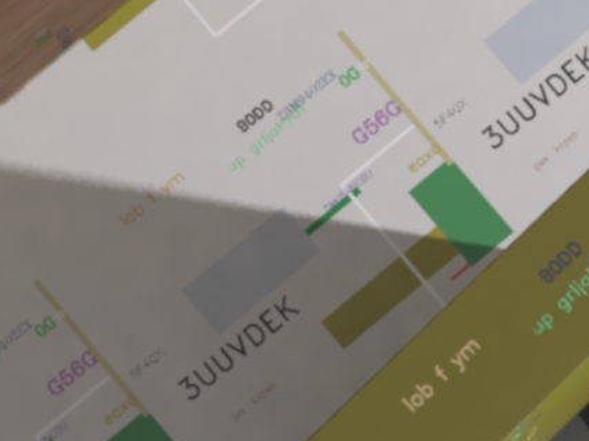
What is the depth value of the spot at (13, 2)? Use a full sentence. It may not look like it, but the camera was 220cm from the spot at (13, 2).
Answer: The spot at (13, 2) is at a depth of 220cm.
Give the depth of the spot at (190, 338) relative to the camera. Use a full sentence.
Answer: In camera coordinates, the spot at (190, 338) has a depth of 174cm.
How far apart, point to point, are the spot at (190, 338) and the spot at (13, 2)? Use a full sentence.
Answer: As the crow flies, the spot at (190, 338) to the spot at (13, 2) is 52cm.
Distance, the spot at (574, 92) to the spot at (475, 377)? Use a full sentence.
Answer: Measured in 3D, the distance from the spot at (574, 92) to the spot at (475, 377) is 36cm.
